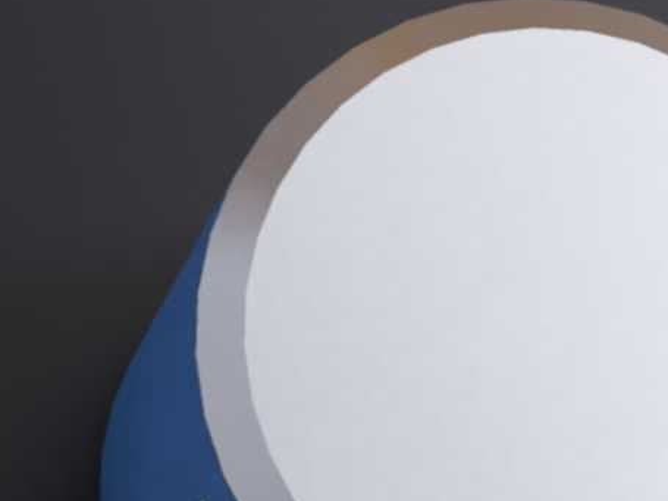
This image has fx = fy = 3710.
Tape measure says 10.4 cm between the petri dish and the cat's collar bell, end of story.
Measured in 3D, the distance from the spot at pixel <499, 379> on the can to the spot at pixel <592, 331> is 1 cm.
